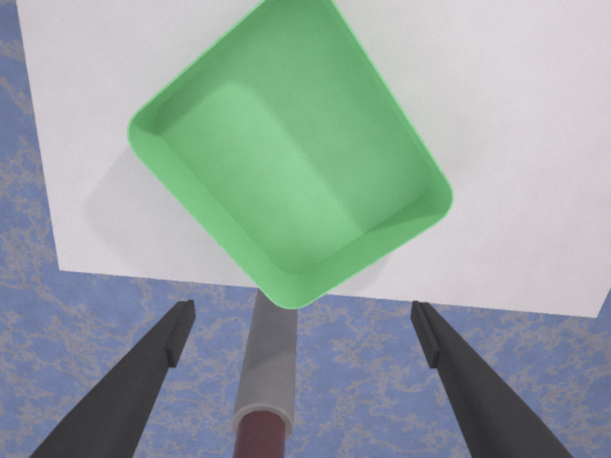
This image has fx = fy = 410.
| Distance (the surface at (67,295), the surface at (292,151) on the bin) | 1400 mm |
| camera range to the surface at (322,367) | 1640 mm |
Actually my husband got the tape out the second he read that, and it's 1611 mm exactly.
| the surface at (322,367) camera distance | 1611 mm |
